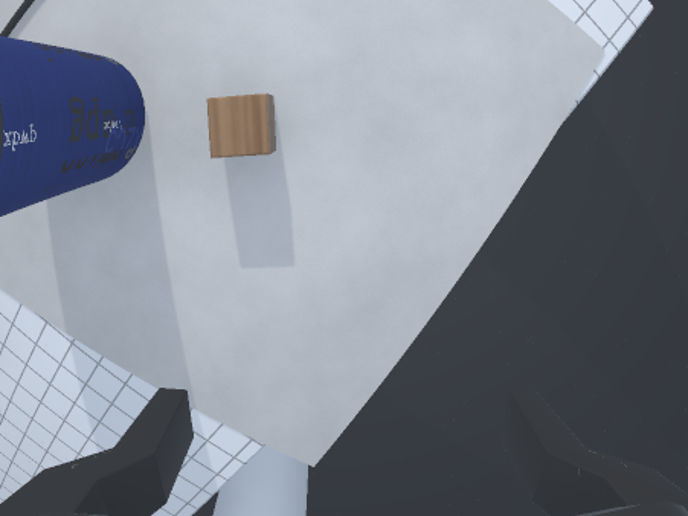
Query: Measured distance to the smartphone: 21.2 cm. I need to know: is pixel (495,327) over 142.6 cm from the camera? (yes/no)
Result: no
